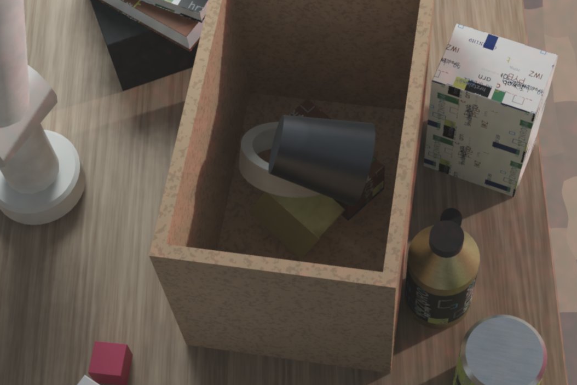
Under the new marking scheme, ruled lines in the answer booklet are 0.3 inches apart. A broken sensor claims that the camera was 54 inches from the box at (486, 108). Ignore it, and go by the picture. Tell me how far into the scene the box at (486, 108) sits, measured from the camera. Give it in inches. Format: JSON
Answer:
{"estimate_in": 41.7}
